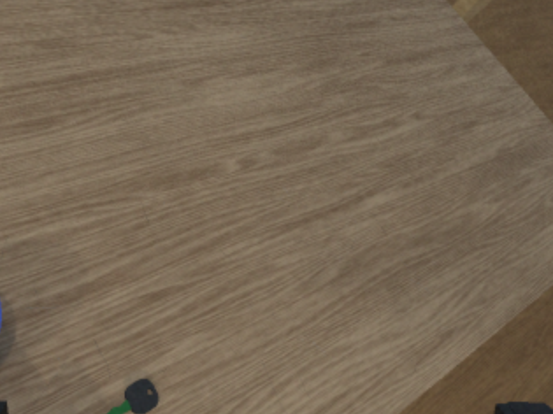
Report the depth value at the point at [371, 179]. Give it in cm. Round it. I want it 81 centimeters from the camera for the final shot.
About 55 centimeters
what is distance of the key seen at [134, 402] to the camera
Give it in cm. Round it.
About 33 centimeters
